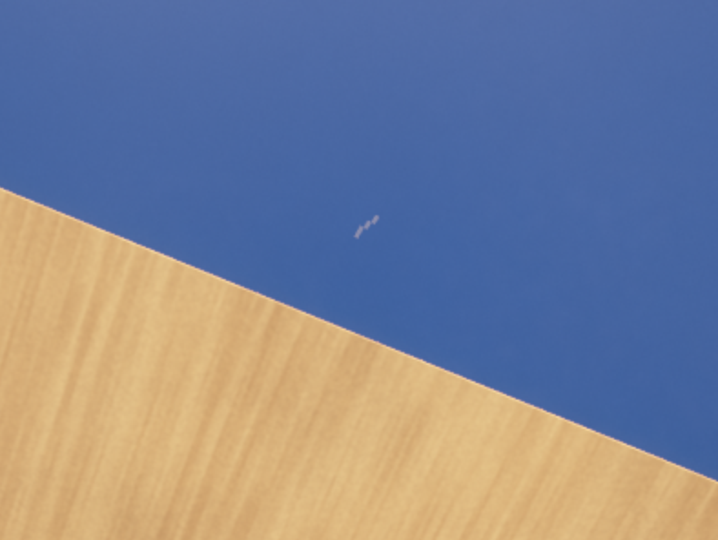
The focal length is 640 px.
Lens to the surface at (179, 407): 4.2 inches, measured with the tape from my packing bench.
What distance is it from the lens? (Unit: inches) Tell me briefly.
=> The answer is 4.2 inches.
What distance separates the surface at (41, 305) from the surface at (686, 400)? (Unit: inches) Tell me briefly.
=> I get 4.3 inches.
